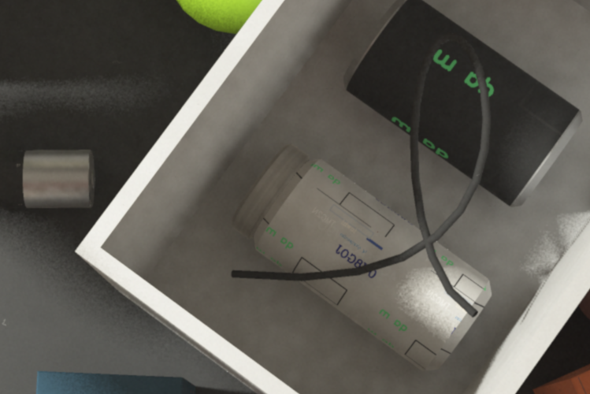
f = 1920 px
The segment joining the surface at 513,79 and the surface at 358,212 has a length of 11.2 centimeters.
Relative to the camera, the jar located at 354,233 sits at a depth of 104 centimeters.
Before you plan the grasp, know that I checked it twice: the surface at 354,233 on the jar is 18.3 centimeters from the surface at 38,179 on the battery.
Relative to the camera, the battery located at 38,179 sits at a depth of 107.7 centimeters.
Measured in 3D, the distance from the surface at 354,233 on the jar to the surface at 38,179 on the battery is 18.3 centimeters.
